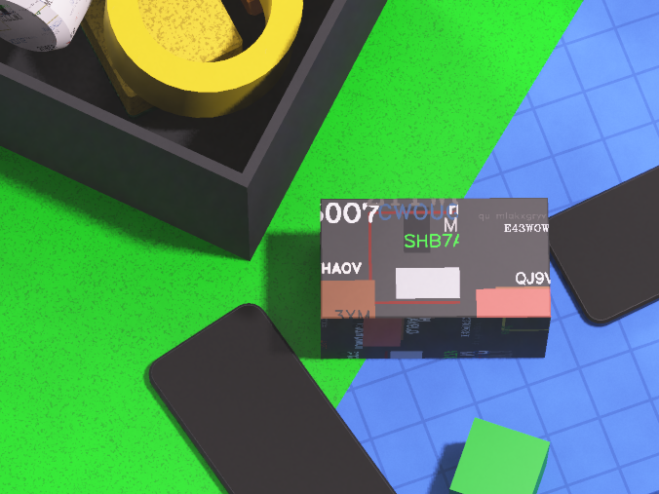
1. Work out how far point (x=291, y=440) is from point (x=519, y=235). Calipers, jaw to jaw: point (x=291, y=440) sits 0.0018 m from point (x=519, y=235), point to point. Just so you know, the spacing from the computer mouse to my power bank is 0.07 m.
It looks closer to 0.17 m, so I'd double-check that 0.0018 m.
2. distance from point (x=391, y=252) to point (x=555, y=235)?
0.12 m
